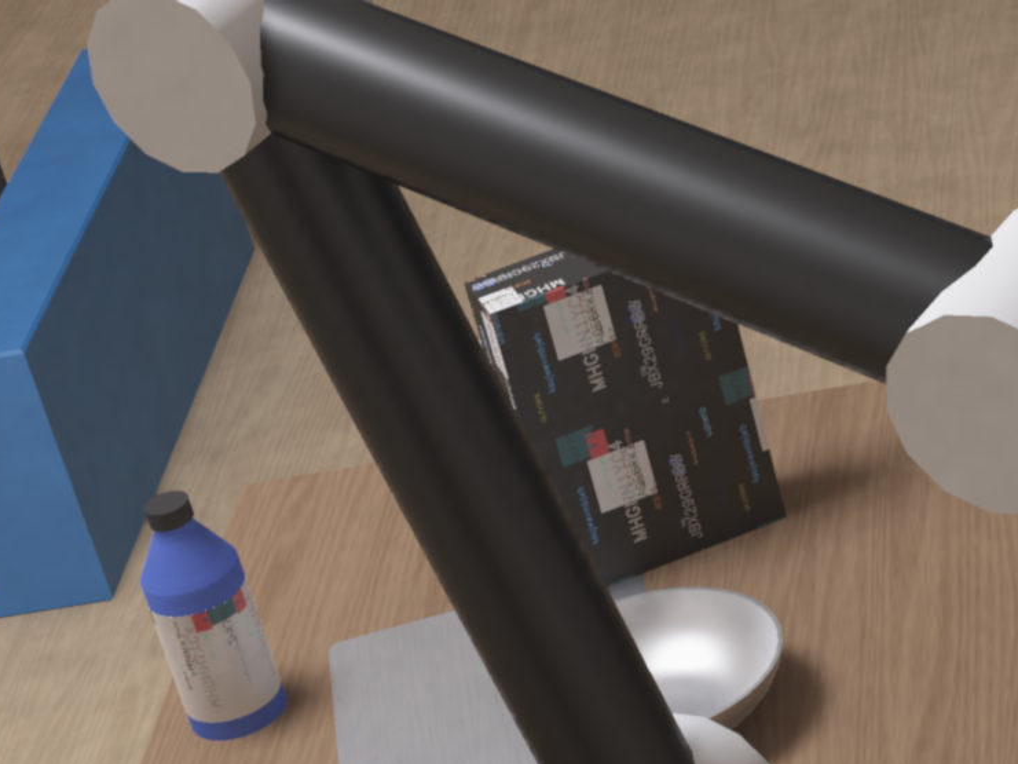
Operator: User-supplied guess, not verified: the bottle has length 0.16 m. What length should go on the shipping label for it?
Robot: About 0.17 m.
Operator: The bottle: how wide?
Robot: About 0.07 m.
